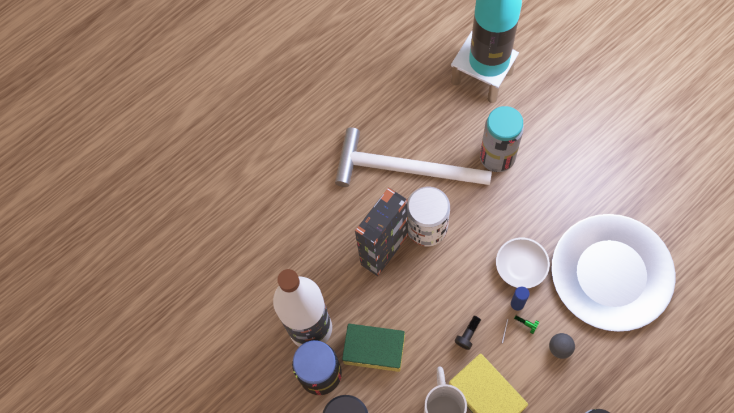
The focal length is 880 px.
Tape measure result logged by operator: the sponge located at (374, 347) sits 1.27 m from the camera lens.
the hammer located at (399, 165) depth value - 1.38 m
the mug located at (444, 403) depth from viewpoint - 1.26 m
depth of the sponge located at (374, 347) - 1.27 m
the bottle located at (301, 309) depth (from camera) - 1.13 m
